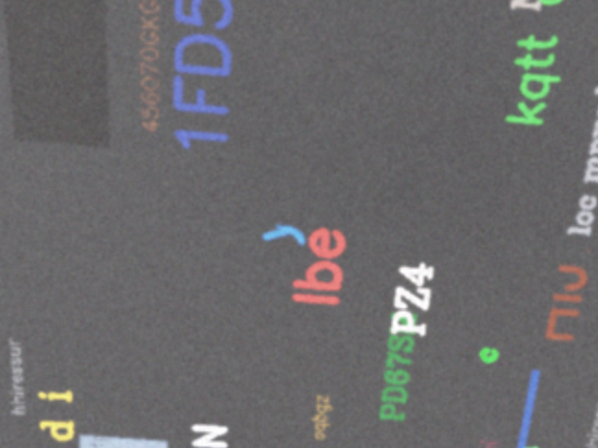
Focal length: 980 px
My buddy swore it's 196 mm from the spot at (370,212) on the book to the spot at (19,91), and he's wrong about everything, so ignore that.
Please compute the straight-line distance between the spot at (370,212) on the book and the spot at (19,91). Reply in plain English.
The direct distance between the spot at (370,212) on the book and the spot at (19,91) works out to 49 mm.

